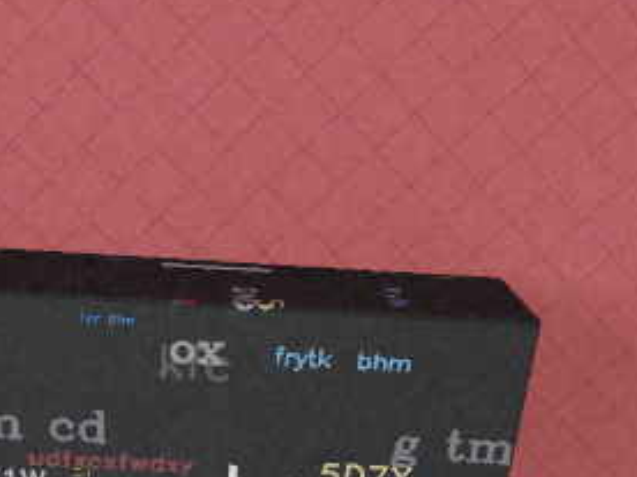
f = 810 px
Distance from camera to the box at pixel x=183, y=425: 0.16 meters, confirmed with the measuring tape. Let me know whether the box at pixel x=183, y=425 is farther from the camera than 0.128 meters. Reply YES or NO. YES
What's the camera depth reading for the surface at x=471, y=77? ~0.175 meters
